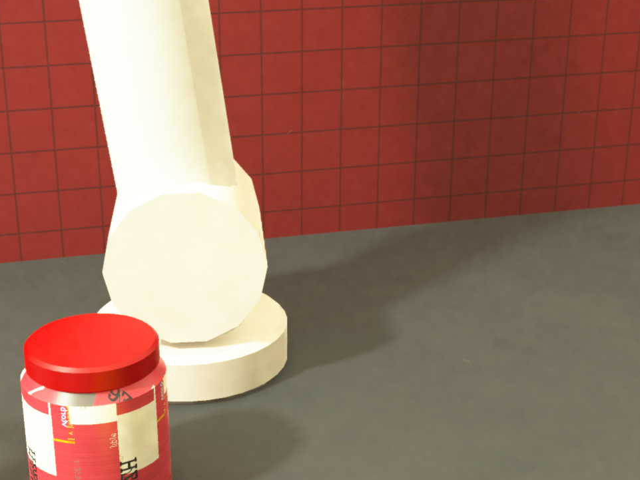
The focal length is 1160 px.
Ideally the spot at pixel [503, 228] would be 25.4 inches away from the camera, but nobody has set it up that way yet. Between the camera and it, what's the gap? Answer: 43.1 inches
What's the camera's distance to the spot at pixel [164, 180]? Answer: 29.2 inches
